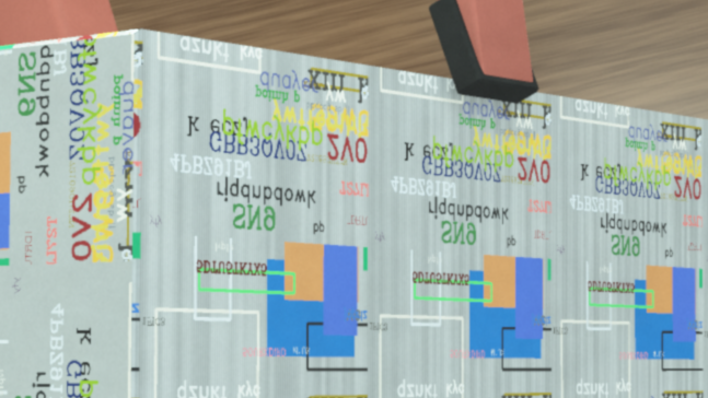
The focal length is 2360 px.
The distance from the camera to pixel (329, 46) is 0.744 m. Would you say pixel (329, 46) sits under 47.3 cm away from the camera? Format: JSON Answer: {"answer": false}
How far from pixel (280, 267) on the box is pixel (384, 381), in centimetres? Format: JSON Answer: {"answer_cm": 3.2}
